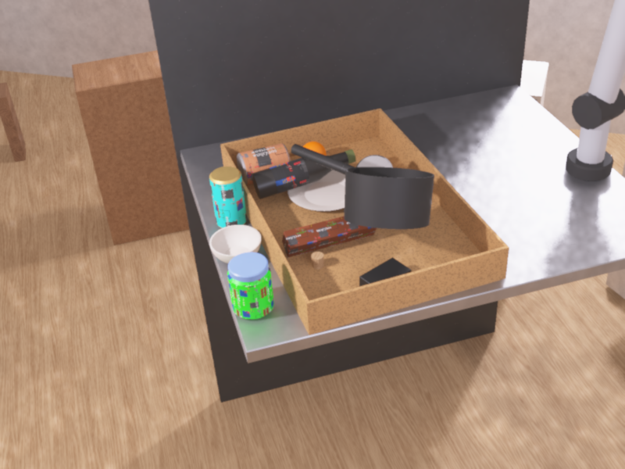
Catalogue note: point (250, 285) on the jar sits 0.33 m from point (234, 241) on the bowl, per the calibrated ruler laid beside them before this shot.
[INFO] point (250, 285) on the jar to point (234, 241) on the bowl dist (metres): 0.33
